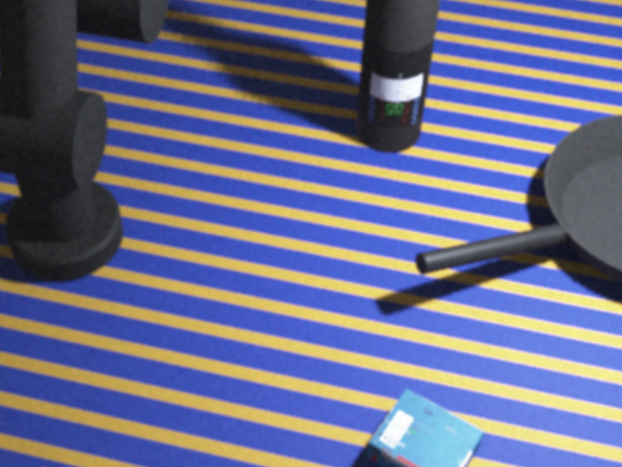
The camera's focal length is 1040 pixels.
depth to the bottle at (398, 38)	42.3 inches
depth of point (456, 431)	37.2 inches
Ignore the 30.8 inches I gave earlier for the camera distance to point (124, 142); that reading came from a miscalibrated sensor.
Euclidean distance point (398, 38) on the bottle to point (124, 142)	13.6 inches
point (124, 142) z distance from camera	47.4 inches
